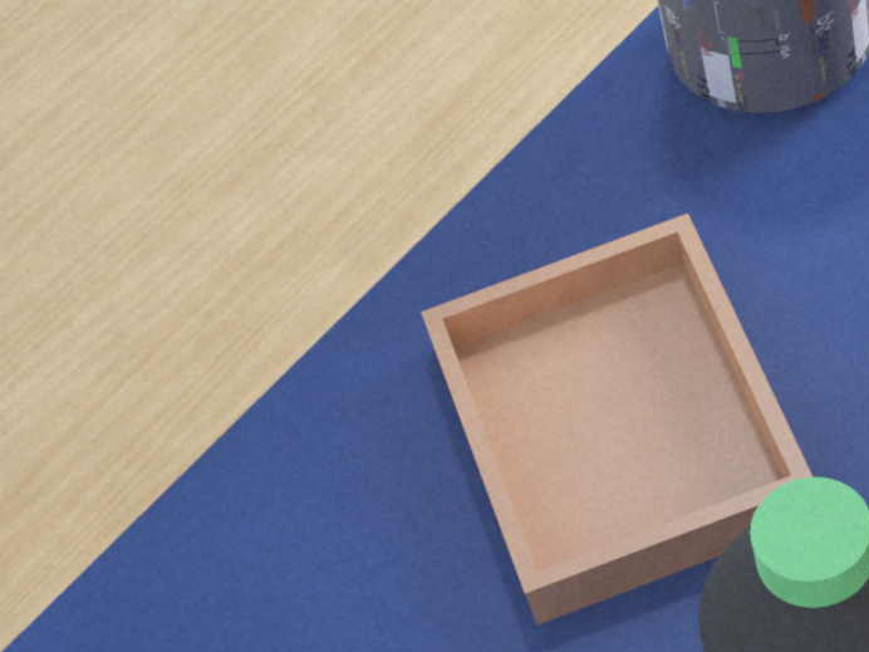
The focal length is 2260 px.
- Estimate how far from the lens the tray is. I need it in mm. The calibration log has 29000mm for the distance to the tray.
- That 29000mm doesn't fit this picture. I'd estimate 746mm.
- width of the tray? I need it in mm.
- 96mm
